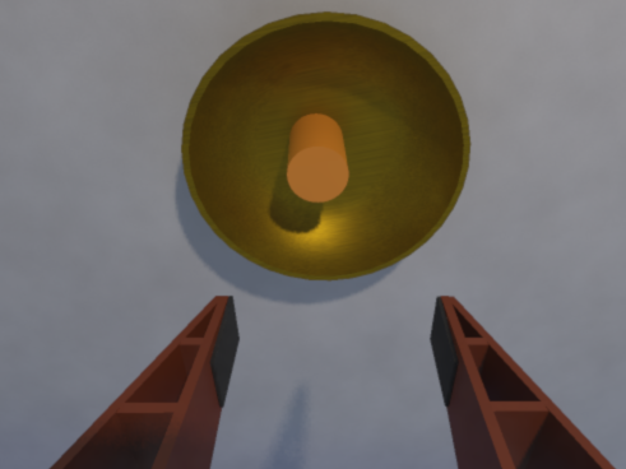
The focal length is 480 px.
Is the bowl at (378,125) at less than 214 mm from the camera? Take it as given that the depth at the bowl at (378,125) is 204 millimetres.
yep
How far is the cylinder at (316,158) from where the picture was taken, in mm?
175 mm
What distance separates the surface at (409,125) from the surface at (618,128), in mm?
98 mm
